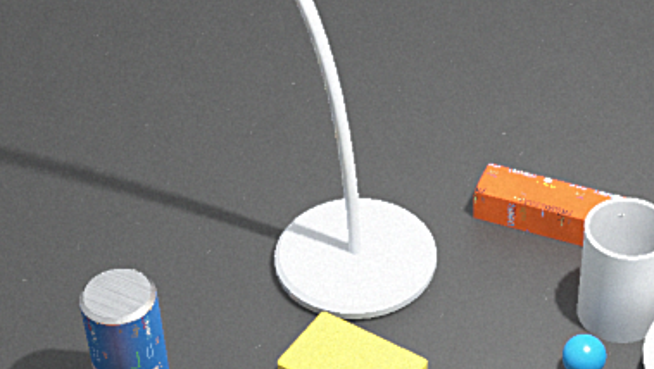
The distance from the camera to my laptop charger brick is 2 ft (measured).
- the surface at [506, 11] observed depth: 6.2 ft.
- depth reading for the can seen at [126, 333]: 4.6 ft.
